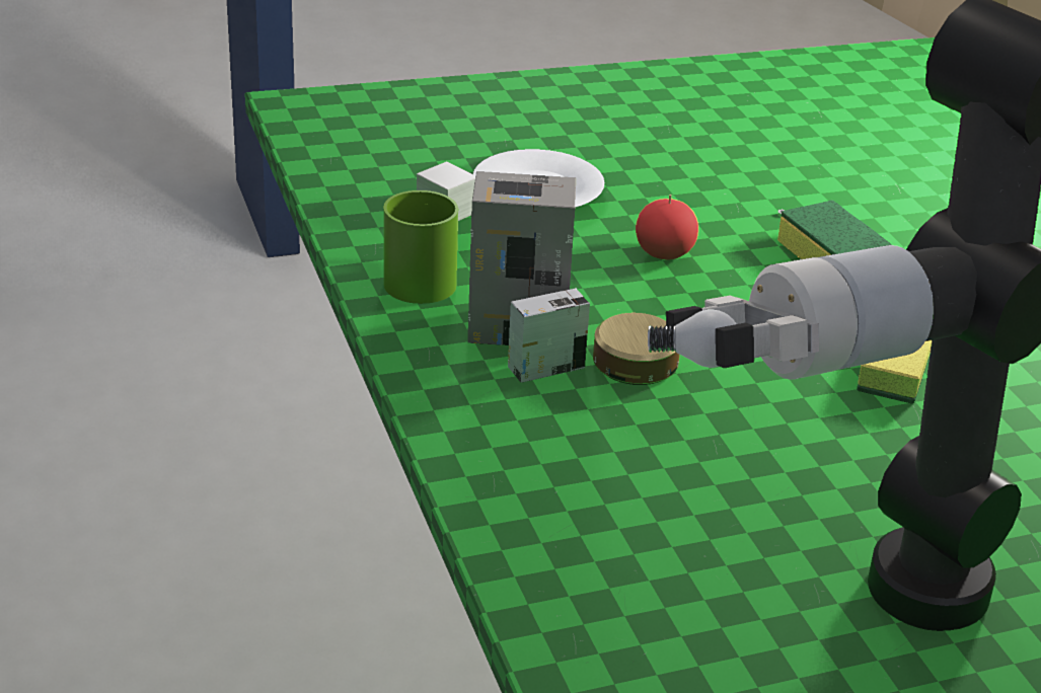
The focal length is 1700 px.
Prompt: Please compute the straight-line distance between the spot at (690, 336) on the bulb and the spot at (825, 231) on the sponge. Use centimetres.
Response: 87 cm

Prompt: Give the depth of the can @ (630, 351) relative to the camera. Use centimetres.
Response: 163.6 cm

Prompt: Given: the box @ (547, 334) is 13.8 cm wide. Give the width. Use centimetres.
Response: 13.8 cm

